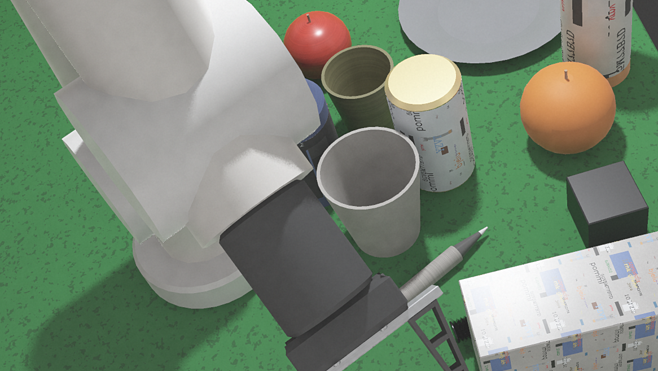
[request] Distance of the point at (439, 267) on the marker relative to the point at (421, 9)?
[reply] approximately 334 mm
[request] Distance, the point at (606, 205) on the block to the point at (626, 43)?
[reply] approximately 185 mm
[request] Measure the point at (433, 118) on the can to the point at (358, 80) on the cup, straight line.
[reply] approximately 160 mm
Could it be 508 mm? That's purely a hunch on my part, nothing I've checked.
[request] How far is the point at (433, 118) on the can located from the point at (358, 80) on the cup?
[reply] approximately 160 mm
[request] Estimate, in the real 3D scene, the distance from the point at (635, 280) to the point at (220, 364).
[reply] approximately 357 mm
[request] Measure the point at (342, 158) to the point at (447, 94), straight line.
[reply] approximately 111 mm
